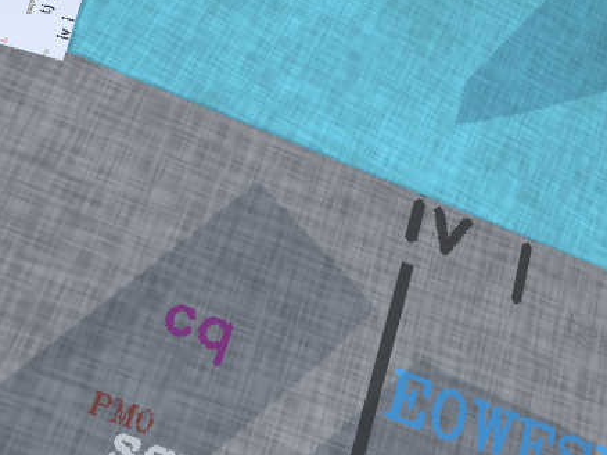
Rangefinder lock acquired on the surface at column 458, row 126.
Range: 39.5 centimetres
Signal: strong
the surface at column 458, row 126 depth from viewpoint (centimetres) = 39.5
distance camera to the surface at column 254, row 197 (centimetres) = 34.7
